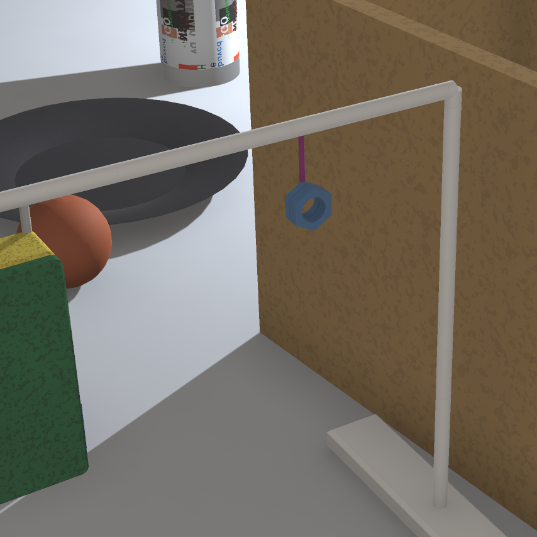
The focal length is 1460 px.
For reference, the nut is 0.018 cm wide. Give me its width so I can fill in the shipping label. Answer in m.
About 0.018 m, going by the photo. Is 0.018 cm a typo?

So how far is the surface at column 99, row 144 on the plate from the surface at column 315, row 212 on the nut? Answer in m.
about 0.521 m

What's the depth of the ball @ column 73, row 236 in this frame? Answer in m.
about 0.853 m

